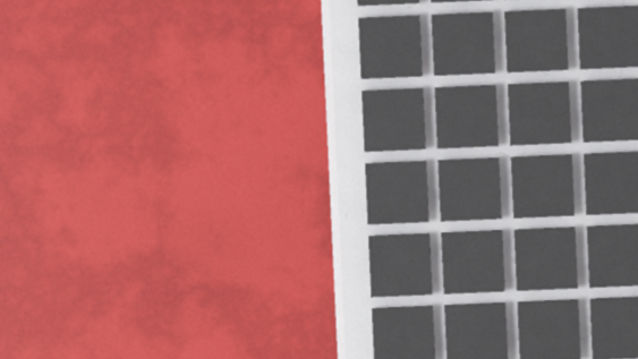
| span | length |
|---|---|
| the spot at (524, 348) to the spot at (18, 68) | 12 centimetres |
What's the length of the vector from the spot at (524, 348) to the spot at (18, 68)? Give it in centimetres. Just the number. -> 12
